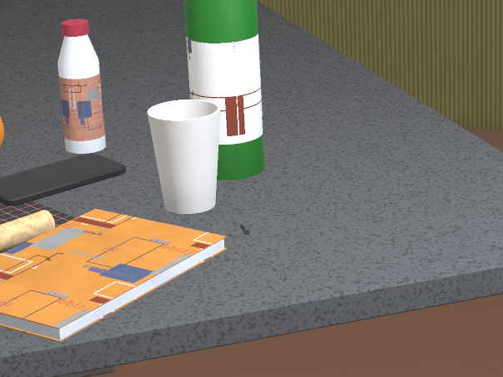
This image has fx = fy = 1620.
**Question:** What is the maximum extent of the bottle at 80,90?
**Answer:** 0.15 meters

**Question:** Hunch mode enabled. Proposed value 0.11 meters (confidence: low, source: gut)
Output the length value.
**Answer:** 0.15 meters

